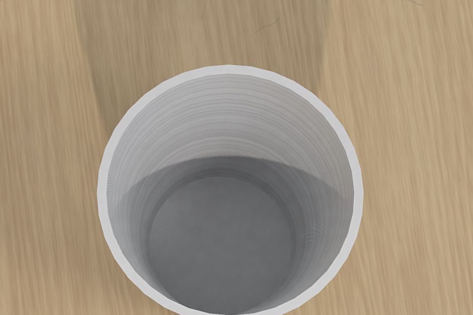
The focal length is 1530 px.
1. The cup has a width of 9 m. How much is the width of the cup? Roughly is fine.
I think there's been a mix-up: it looks like 9 centimeters, not 9 m.
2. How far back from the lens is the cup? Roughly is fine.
58 centimeters
